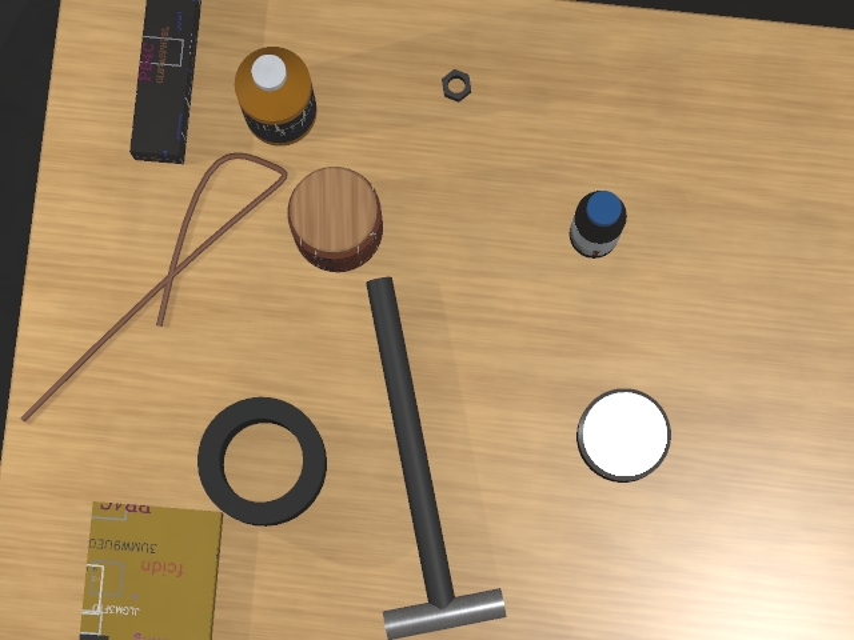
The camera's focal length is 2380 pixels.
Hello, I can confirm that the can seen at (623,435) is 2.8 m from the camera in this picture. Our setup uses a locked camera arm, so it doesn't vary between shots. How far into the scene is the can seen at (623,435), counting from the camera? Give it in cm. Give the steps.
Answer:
Depth ≈ 280.0 cm (your figure)
There's nothing to calculate: the depth is 280.0 cm.
